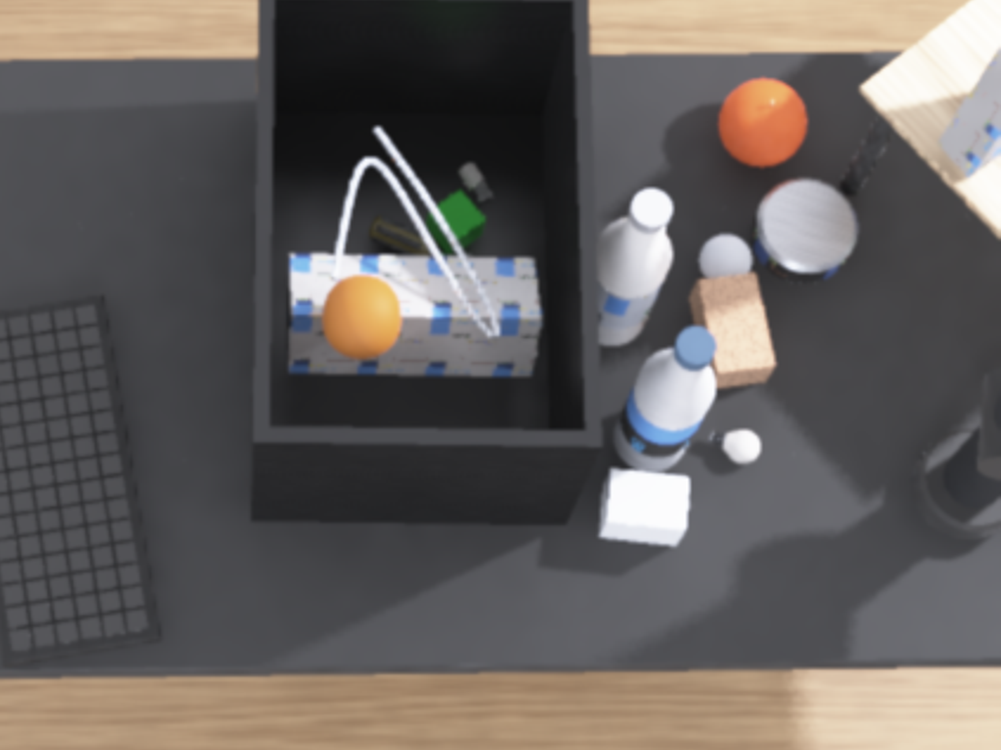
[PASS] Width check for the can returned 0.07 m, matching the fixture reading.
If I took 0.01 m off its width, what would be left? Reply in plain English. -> That comes to 0.06 m.
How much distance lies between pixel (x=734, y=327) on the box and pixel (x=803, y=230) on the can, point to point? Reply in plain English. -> Straight line: 0.09 m.
